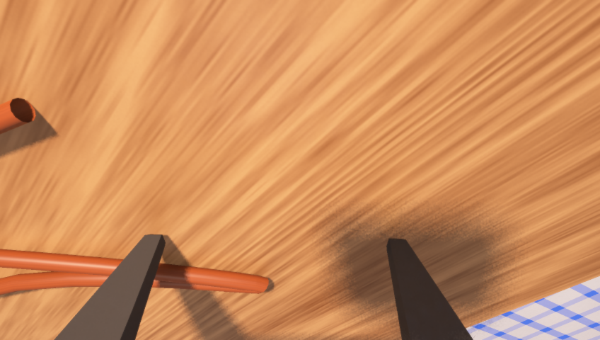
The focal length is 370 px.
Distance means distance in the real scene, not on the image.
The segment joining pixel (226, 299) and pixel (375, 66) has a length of 13 cm.
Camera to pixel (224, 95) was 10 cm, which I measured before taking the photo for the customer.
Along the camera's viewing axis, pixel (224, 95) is 10 cm out.
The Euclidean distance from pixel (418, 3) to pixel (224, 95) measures 5 cm.
